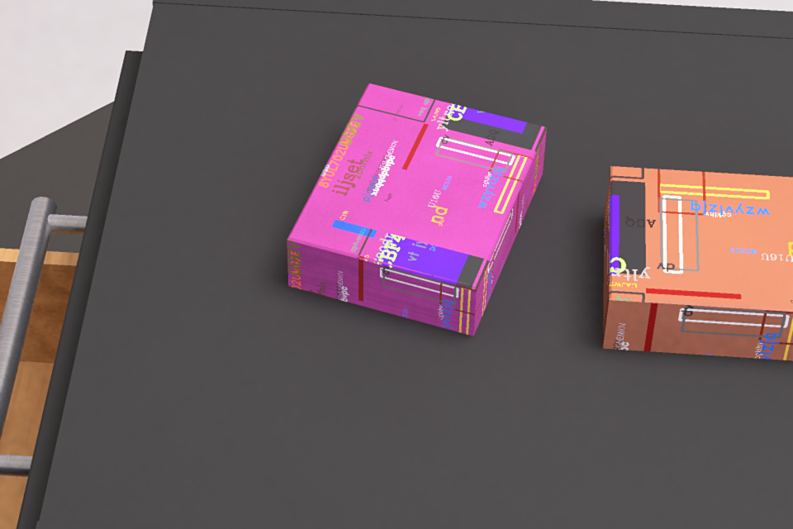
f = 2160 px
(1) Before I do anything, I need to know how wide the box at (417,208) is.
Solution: 76 millimeters
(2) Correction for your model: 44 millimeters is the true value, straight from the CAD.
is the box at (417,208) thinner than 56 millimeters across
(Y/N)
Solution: Y
